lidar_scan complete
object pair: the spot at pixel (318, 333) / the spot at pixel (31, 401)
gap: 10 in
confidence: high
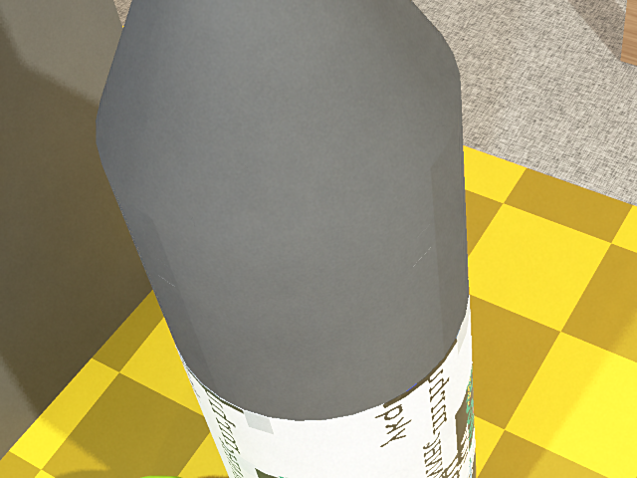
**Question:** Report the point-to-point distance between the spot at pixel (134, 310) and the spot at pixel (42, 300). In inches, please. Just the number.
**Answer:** 2.6

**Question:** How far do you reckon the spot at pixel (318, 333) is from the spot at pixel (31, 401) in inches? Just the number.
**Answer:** 10

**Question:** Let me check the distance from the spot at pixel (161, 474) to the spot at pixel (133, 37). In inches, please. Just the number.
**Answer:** 10.6

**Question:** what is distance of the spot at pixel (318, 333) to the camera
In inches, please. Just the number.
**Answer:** 10.5

